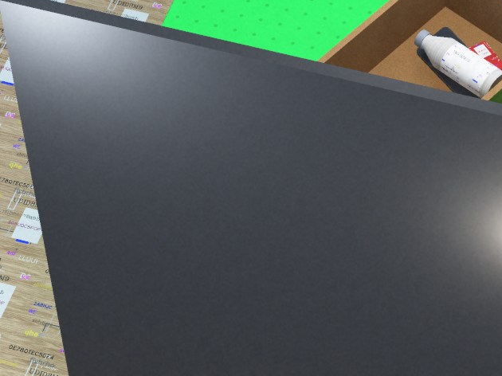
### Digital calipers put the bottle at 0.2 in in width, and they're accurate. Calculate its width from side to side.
It looks closer to 0.2ft, so I'd double-check that 0.2 in.

